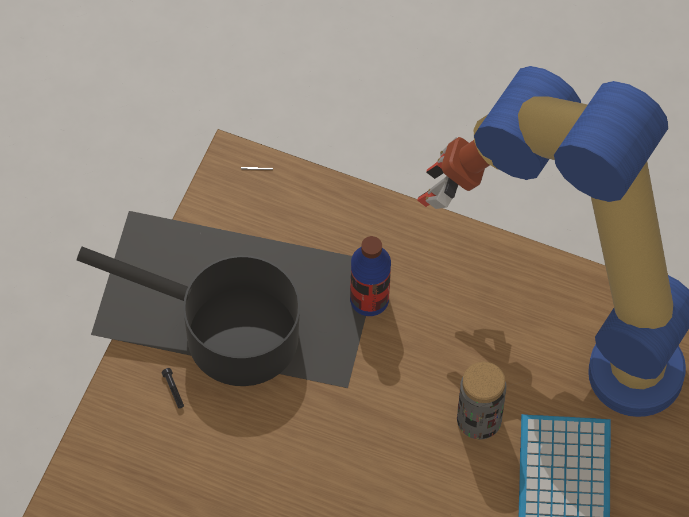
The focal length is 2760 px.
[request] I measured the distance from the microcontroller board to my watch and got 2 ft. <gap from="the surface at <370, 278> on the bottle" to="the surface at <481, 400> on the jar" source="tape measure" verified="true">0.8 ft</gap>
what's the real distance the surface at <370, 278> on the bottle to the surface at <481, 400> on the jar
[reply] 0.8 ft
